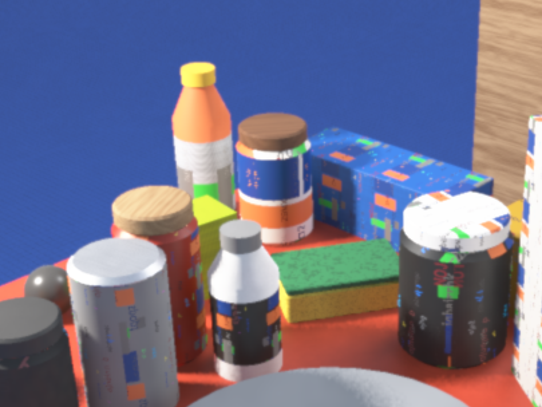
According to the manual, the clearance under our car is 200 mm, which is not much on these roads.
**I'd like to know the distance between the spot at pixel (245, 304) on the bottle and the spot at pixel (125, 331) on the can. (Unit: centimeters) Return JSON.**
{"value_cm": 9.7}

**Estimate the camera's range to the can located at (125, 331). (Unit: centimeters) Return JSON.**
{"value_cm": 74.5}

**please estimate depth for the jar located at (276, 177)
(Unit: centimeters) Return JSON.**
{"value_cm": 99.4}

